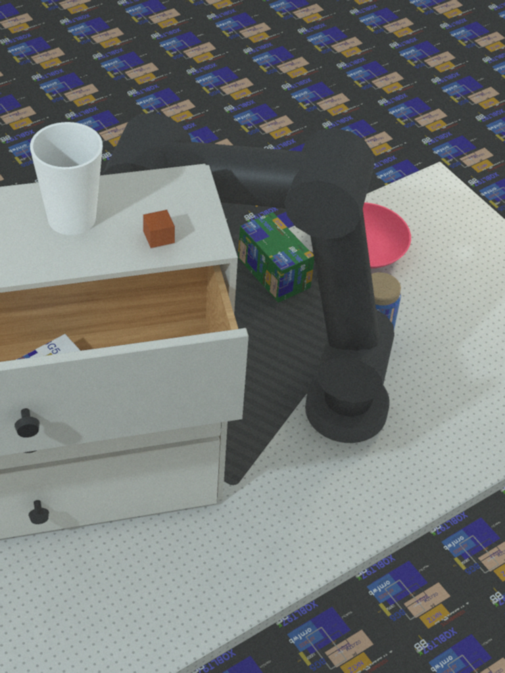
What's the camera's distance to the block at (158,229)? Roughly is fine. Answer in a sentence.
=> The block at (158,229) sits 1.4 metres from the camera.
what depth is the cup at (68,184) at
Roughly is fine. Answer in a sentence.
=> The cup at (68,184) sits 1.4 metres from the camera.
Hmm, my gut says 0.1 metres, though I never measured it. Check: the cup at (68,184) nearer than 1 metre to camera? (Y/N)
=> N
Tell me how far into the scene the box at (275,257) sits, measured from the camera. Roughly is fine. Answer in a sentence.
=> The camera sees the box at (275,257) at a depth of 2 metres.
